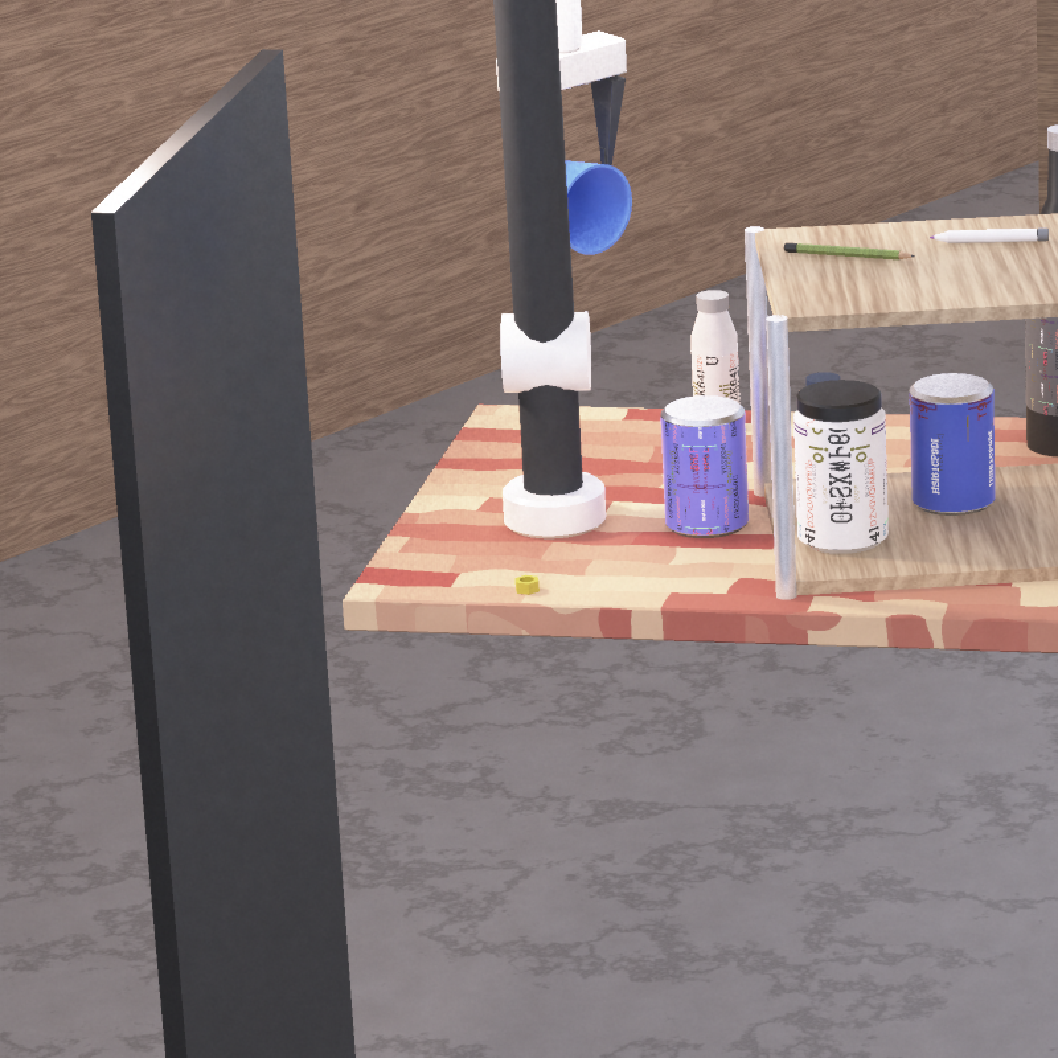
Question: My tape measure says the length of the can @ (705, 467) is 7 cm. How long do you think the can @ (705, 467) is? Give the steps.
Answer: True span = 7.0 cm (your figure)
Answer: 7.0 cm
